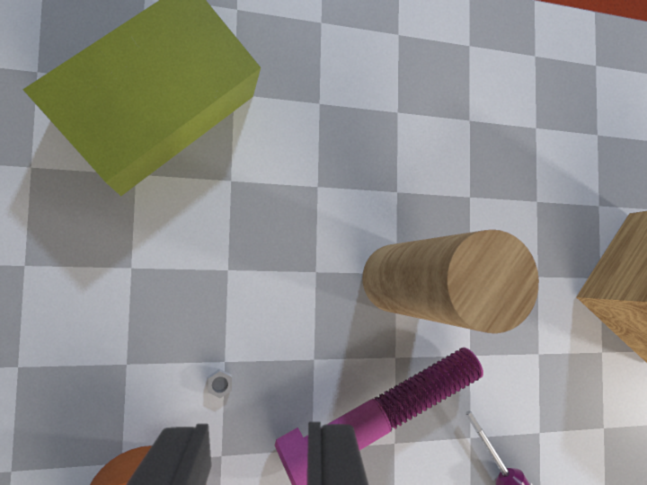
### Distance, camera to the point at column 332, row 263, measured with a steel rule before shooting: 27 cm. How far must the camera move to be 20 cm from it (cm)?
7

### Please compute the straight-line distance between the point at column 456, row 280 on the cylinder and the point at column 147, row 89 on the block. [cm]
16

